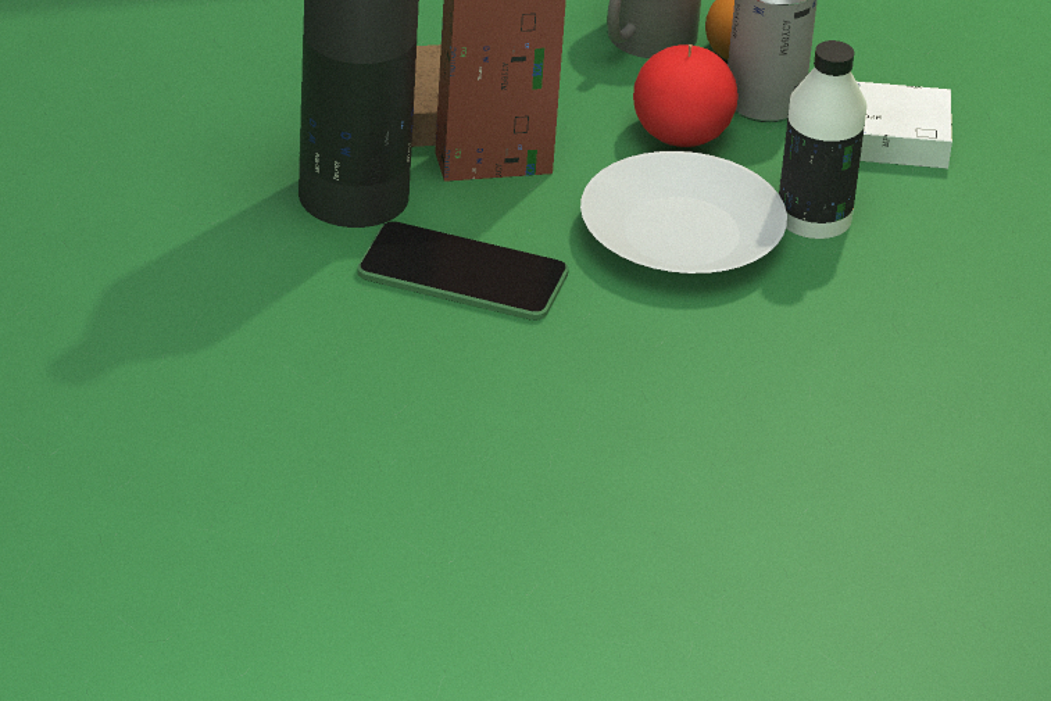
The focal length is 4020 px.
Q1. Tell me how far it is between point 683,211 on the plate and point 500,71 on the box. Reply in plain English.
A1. Straight-line distance, point 683,211 on the plate to point 500,71 on the box: 0.18 metres.

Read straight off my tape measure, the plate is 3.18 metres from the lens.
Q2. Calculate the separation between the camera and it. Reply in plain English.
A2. Measured from the camera, the plate is 3.18 metres away.

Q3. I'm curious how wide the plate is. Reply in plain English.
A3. Width-wise, the plate comes in at 0.16 metres.

